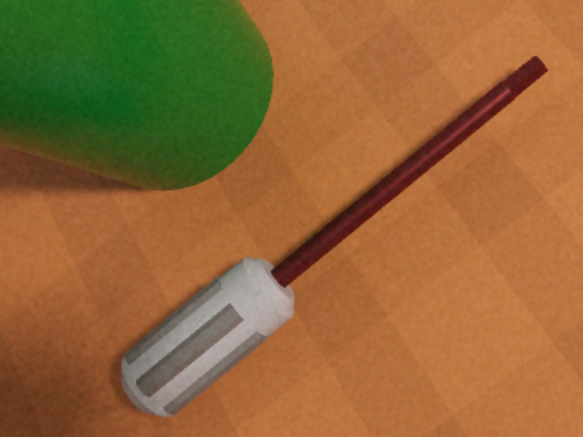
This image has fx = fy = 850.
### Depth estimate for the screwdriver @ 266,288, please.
Somewhere near 7.8 inches.

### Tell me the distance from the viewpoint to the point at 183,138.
I'd estimate 8.1 inches.

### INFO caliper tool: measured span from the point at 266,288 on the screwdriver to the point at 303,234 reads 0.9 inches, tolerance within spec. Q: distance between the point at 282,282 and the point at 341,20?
2.8 inches

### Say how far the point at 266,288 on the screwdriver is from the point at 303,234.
It comes to 0.9 inches.

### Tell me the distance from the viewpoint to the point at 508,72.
7.7 inches.

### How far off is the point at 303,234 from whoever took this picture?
The camera is 8.2 inches from the point at 303,234.

